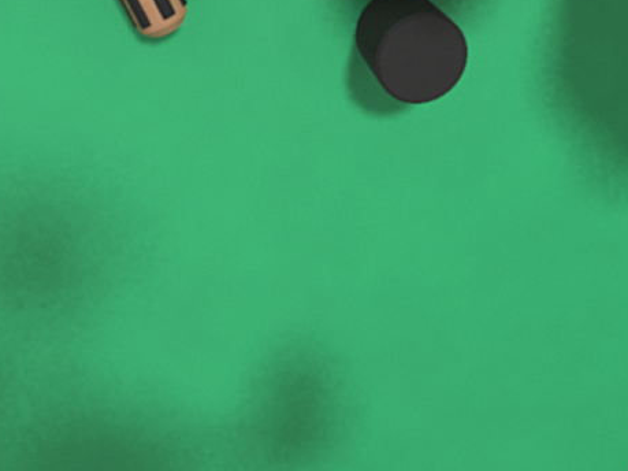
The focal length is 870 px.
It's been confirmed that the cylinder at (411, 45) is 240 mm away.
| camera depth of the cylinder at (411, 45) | 240 mm |
